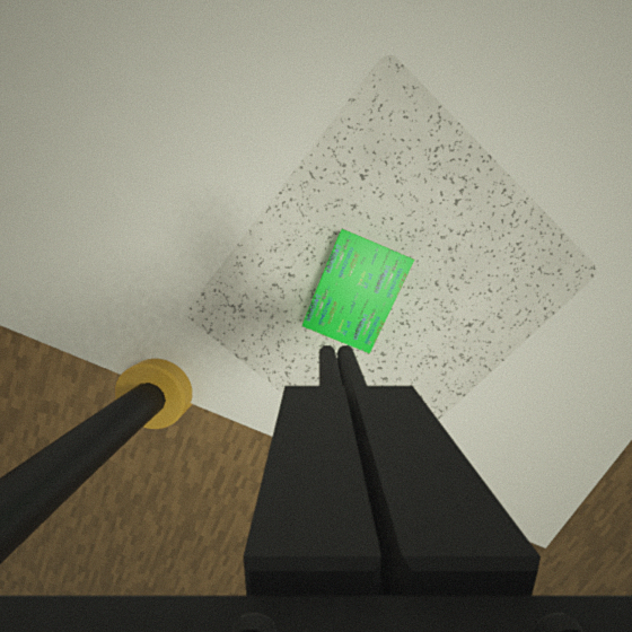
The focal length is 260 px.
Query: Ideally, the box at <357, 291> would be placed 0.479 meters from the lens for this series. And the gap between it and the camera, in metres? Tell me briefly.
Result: Estimated at 0.285 meters.
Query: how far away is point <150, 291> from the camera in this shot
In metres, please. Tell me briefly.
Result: Point <150, 291> sits about 0.323 meters away.
